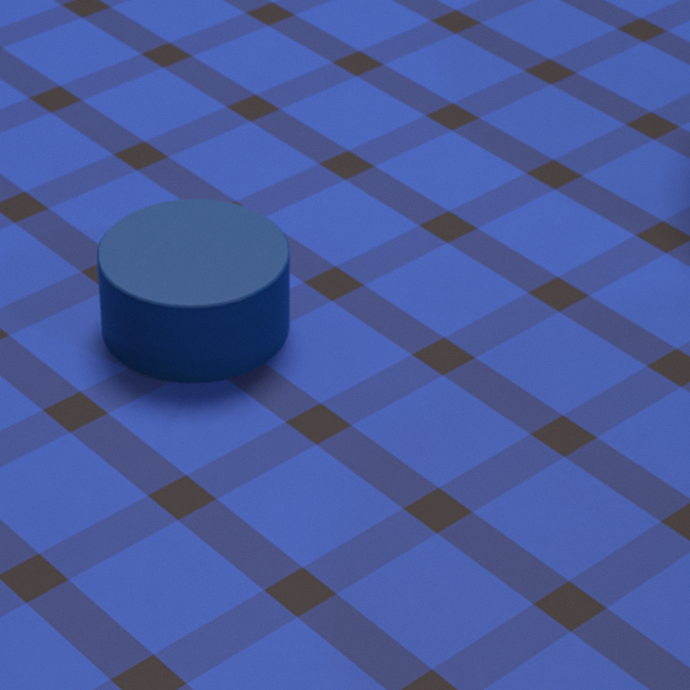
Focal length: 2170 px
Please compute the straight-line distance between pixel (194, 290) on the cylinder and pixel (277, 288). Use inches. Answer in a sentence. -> The segment joining pixel (194, 290) on the cylinder and pixel (277, 288) has a length of 0.7 inches.
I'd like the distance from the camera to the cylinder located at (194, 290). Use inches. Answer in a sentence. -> The cylinder located at (194, 290) is at a depth of 17.6 inches.
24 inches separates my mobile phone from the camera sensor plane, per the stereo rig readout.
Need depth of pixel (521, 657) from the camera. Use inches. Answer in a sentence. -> Measured from the camera, pixel (521, 657) is 15.4 inches away.
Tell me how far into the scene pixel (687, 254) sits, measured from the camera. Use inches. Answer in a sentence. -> Seen from the camera, pixel (687, 254) lies at a depth of 19.6 inches.
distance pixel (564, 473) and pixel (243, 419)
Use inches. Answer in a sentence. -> A straight line from pixel (564, 473) to pixel (243, 419) would be 2.6 inches long.
